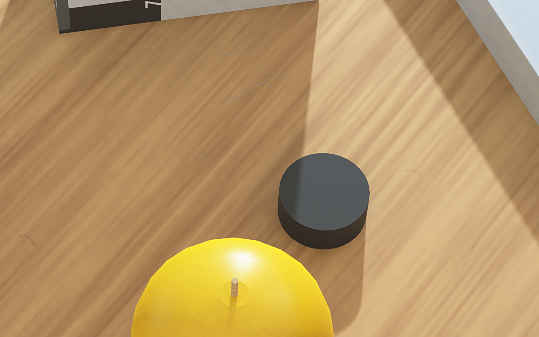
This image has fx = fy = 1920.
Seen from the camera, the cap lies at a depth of 791 mm.
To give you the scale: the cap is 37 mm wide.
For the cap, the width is 37 mm.
